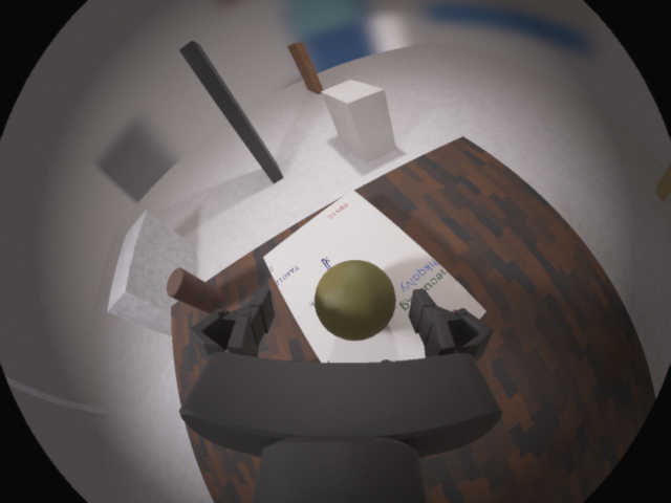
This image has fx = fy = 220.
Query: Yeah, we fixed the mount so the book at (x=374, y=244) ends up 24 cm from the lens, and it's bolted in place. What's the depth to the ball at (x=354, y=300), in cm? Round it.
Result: Approximately 15 cm
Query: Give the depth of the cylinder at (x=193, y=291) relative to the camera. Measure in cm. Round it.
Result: Approximately 26 cm
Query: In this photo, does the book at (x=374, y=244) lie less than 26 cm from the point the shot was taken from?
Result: Yes
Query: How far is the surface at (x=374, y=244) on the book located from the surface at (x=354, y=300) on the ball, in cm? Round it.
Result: Approximately 11 cm
